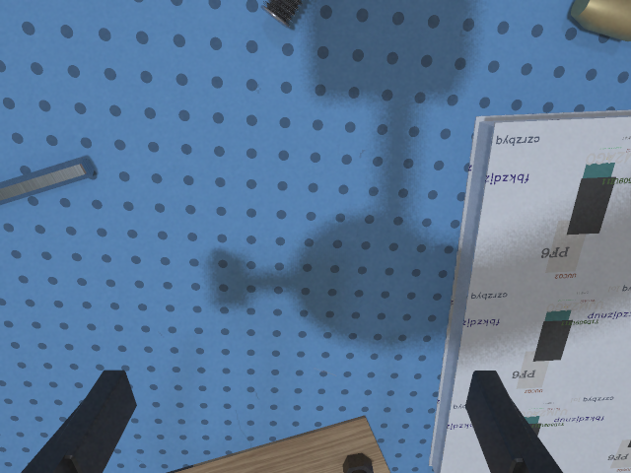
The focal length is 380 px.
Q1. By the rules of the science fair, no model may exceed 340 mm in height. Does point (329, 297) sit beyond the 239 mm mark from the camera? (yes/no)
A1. no

